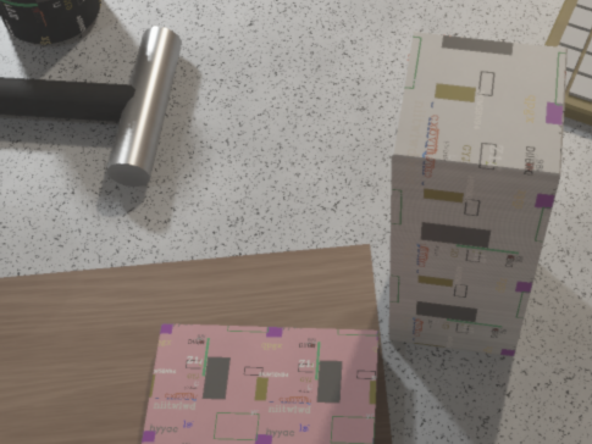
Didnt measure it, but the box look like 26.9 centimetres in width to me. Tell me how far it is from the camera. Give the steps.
Physical span ≈ 7.2 cm
Opposite edges: (391, 186), (553, 203)
Span in the image = sqrt((553 - 391)^2 + (203 - 186)^2) = 163 px
Focal length ≈ 1050 px
Distance from the camera = focal length * physical span / span in the image = 1050 * 7.2 / 163 = 46.4 cm
